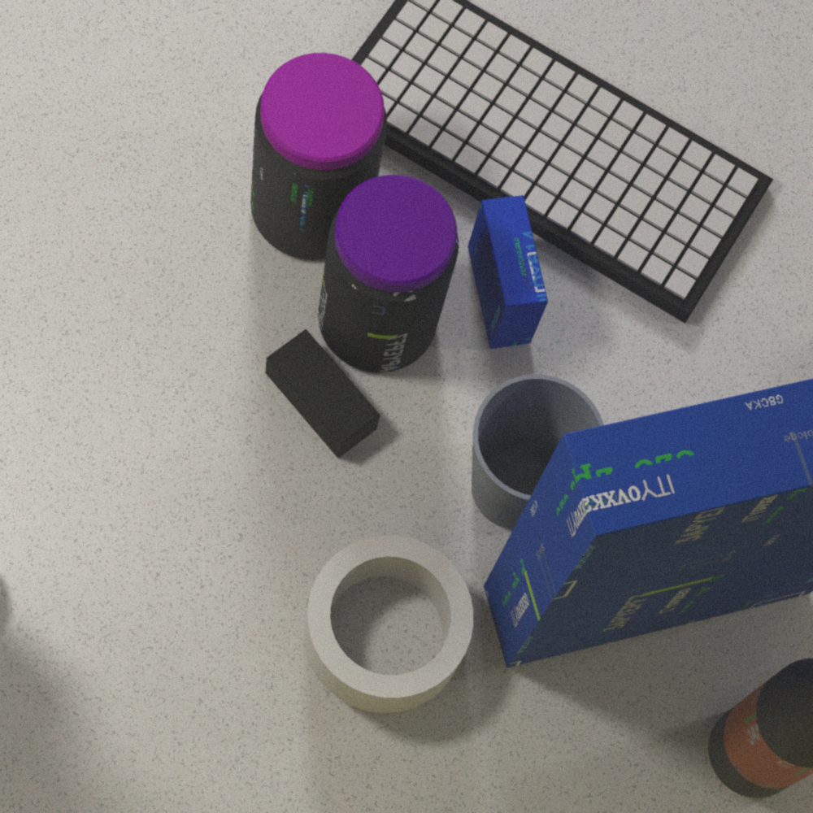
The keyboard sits 136 cm from the camera.
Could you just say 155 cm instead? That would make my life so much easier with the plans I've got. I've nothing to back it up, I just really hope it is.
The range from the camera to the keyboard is 136 cm.
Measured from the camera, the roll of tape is 123 cm away.
